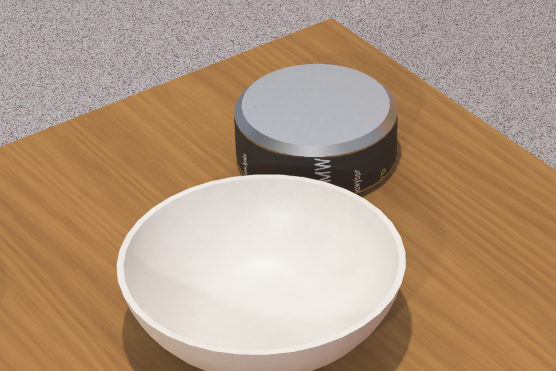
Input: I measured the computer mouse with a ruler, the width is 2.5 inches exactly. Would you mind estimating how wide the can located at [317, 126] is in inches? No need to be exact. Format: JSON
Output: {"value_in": 3}
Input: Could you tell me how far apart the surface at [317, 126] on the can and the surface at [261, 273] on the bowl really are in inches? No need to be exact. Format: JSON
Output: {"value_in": 4}
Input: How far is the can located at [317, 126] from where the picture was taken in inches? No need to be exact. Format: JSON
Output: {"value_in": 36}
